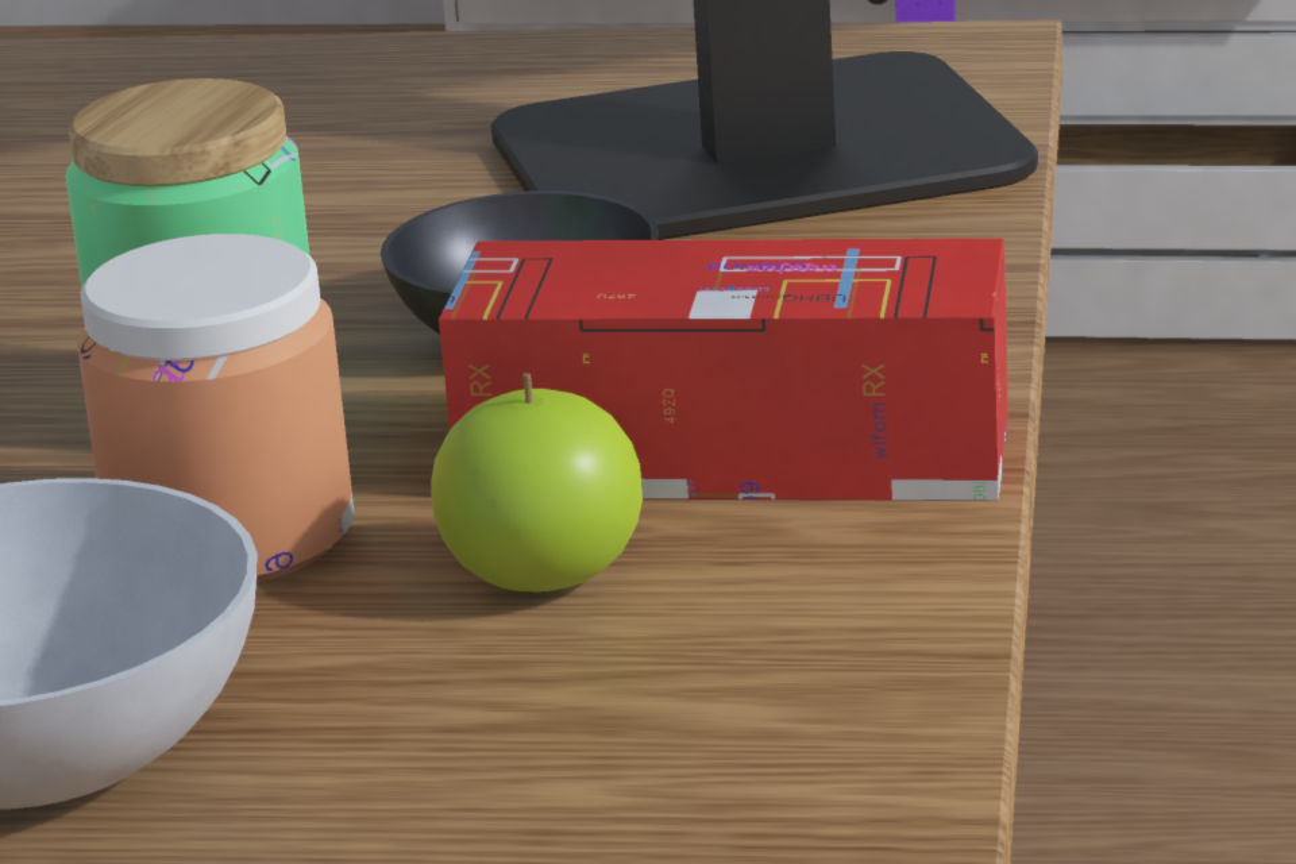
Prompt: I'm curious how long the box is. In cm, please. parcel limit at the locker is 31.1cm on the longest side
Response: 20 cm.

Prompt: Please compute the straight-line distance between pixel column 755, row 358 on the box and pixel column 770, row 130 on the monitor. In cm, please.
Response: 32.6 cm.

